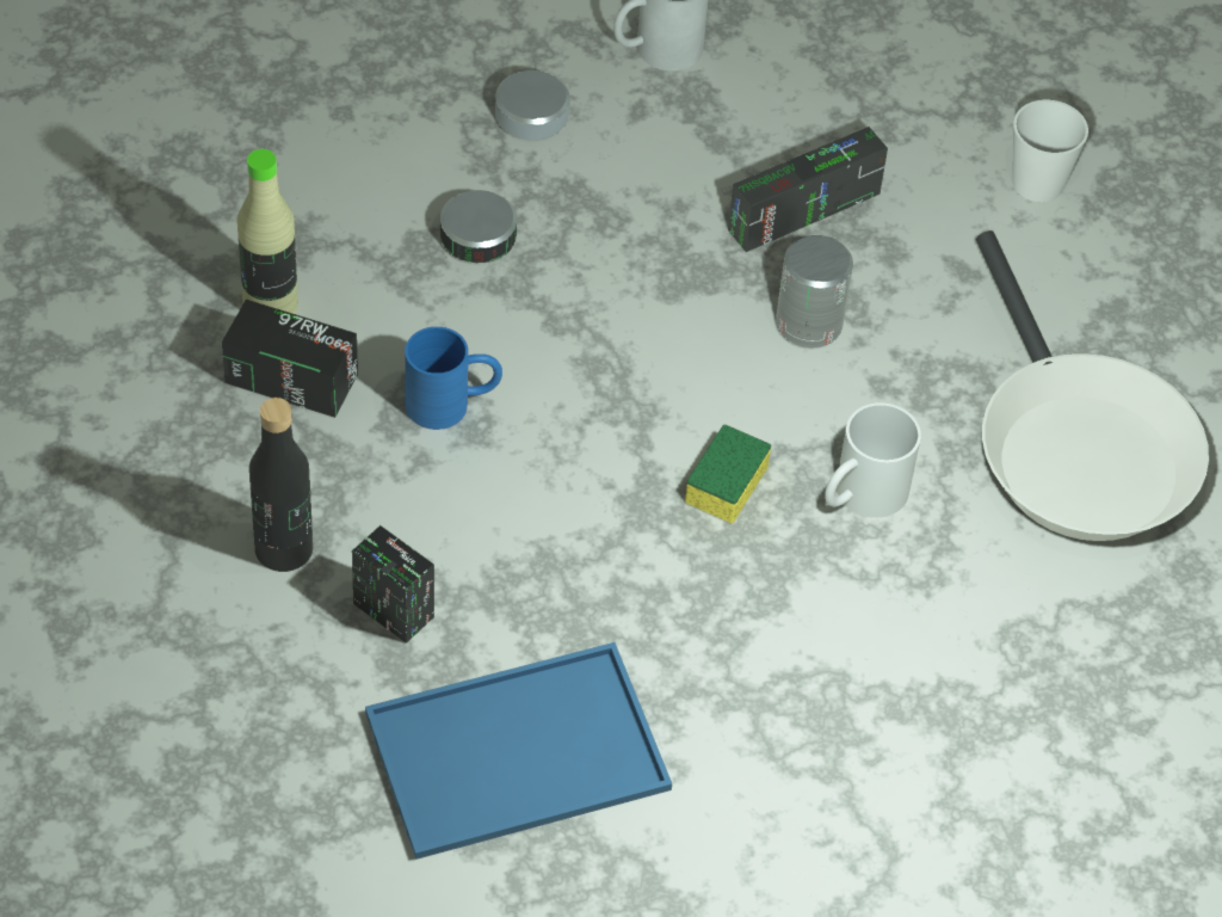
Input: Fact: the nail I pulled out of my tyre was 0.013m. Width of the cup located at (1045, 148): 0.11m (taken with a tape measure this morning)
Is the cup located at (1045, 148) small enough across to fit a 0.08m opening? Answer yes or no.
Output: no
